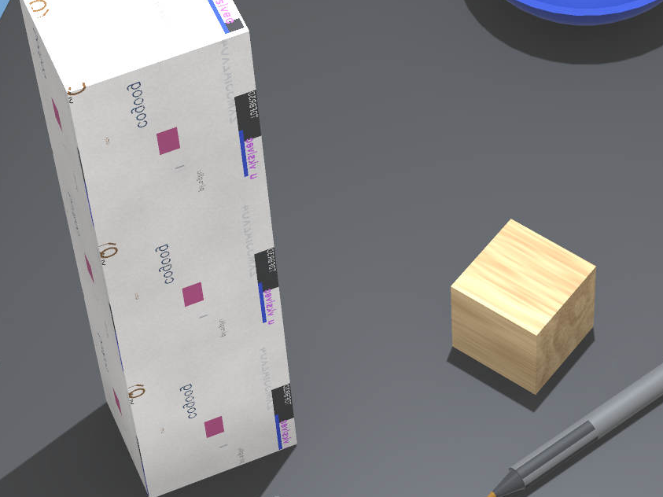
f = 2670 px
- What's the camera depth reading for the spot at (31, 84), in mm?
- About 872 mm
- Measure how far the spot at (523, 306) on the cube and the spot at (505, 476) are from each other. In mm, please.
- About 49 mm
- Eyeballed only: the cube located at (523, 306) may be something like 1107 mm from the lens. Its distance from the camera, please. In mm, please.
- About 771 mm
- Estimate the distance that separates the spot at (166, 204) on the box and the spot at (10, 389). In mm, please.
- About 147 mm
